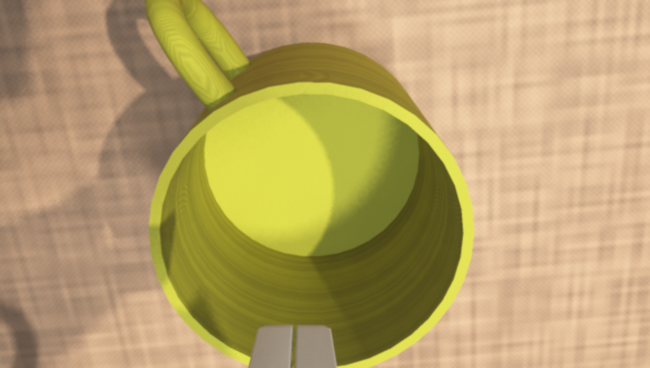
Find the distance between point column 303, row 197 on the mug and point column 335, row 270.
approximately 3.2 cm
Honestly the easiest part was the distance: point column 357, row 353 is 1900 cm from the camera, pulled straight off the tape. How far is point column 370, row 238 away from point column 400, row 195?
approximately 2.2 cm
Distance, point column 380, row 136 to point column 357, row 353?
approximately 8.7 cm
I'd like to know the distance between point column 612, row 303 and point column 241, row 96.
approximately 20.4 cm
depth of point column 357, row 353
It looks closer to 18.7 cm, so I'd double-check that 1900 cm.
